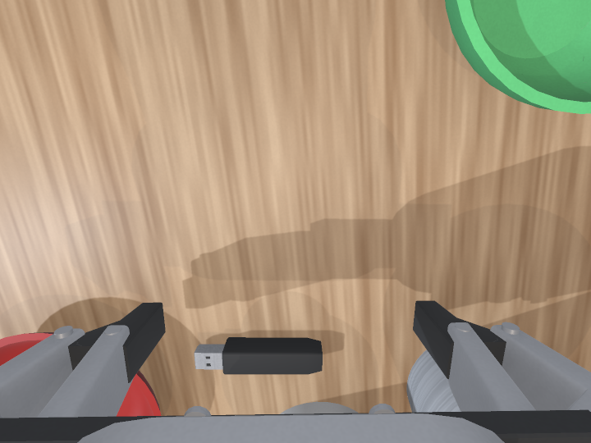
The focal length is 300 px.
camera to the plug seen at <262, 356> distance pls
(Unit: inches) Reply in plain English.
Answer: Maybe 4.8 inches.
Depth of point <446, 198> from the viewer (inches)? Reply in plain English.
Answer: 4.6 inches.
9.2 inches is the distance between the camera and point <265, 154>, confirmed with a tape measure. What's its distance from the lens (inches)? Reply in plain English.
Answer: 9.2 inches.
